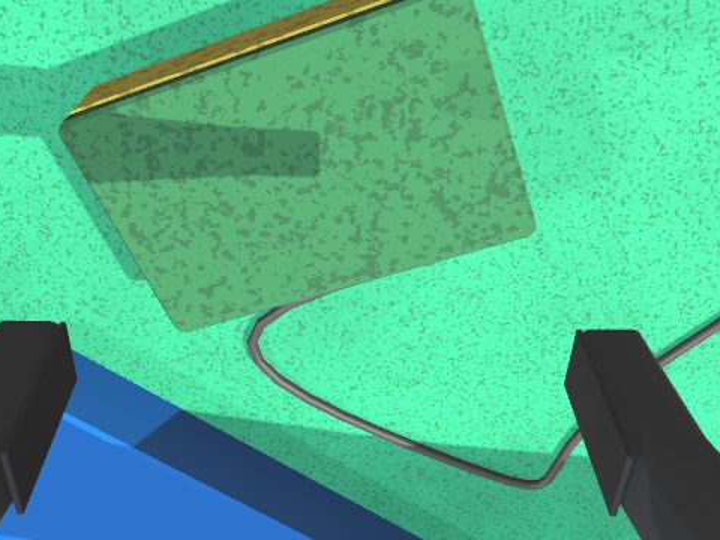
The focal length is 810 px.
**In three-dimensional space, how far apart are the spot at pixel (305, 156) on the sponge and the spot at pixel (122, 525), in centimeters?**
~18.1 cm

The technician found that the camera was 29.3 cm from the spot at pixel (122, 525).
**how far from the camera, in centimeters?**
29.3 cm

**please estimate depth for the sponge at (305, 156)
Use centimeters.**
~18.6 cm

